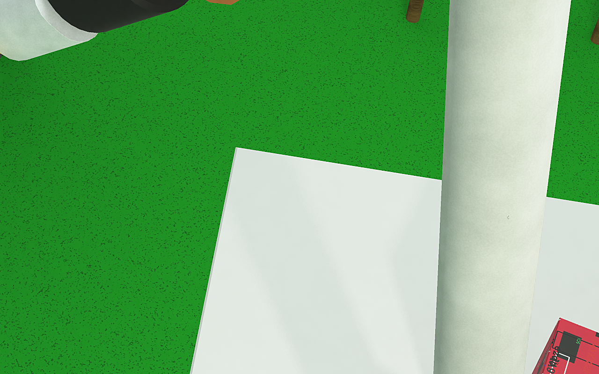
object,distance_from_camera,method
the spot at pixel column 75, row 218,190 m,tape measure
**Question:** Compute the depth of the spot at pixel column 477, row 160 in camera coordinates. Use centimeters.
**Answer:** 51 cm

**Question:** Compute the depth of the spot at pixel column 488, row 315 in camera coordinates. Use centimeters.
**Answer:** 57.4 cm

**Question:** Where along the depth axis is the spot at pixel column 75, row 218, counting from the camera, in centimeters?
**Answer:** 190 m can't be right. It looks like about 192.3 cm.

